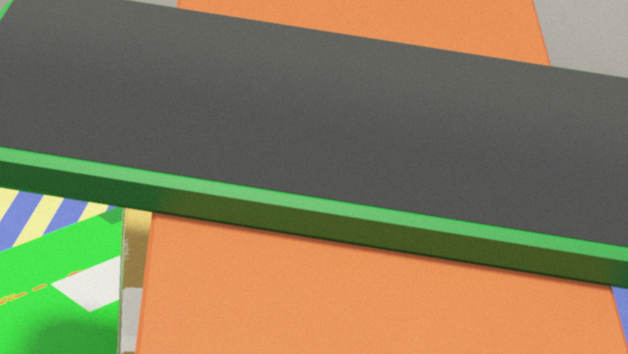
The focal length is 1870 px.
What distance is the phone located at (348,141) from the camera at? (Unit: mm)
345 mm
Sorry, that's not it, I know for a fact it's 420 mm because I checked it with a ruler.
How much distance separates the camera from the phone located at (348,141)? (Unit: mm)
420 mm
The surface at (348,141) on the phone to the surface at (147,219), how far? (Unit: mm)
113 mm
